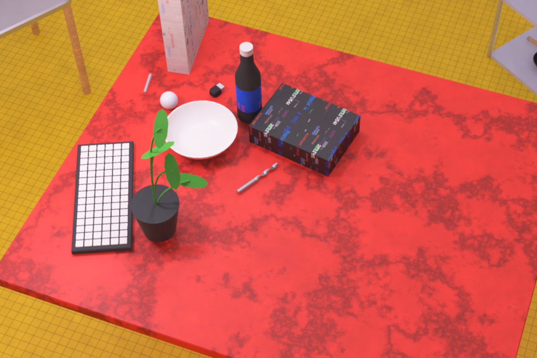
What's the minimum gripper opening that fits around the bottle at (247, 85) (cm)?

6

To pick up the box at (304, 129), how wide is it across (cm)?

22

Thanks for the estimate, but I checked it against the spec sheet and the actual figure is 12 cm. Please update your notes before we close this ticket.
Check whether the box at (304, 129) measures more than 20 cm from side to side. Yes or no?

No.

